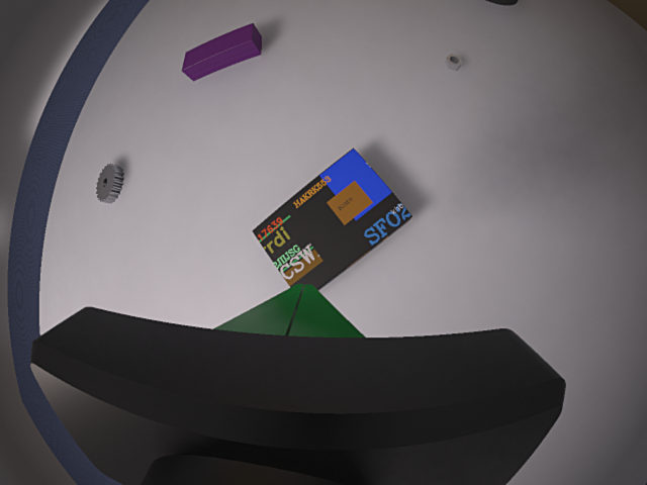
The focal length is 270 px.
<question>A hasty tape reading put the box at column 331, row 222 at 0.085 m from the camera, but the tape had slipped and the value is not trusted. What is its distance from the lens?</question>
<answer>0.218 m</answer>
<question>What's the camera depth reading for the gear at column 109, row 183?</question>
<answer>0.296 m</answer>
